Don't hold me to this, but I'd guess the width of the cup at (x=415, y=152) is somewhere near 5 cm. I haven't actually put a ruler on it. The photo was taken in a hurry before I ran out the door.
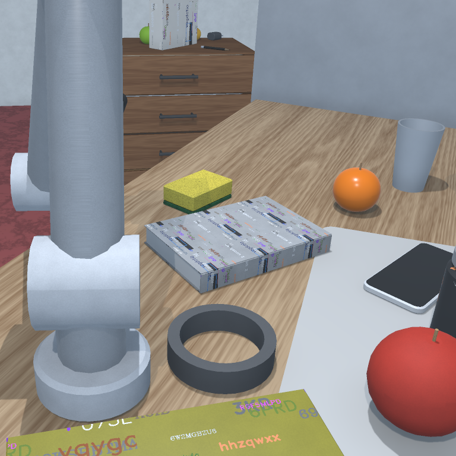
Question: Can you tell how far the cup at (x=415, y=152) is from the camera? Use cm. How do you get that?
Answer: Actual size ~ 5.5 cm
Endpoints: (395, 153), (434, 157)
Size in pixels = sqrt((434 - 395)**2 + (157 - 153)**2) = 39 px
Focal length ~ 580 px
Depth = focal length * actual size / size in pixels = 580 * 5.5 / 39 = 81.8 cm
